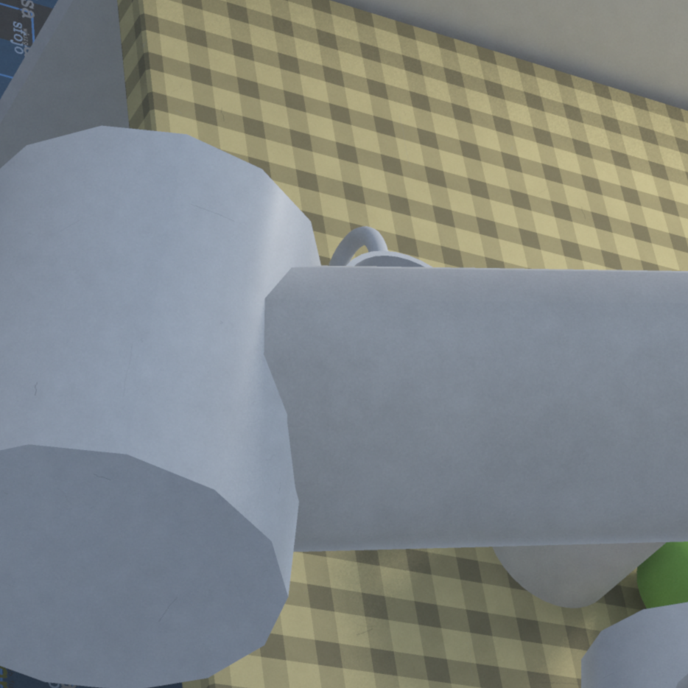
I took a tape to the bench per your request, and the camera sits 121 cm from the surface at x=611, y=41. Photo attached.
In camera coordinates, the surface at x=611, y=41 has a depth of 121 cm.
